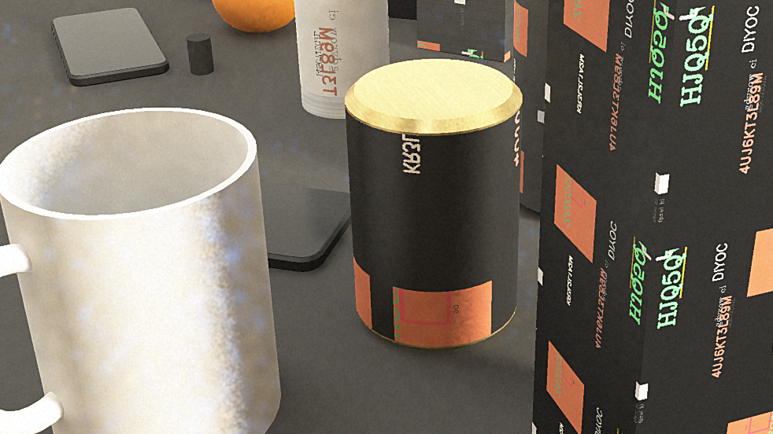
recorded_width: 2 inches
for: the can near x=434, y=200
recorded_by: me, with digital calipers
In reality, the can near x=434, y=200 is 2 inches wide.
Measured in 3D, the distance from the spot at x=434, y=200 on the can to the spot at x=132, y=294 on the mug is 4 inches.
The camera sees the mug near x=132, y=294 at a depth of 10 inches.
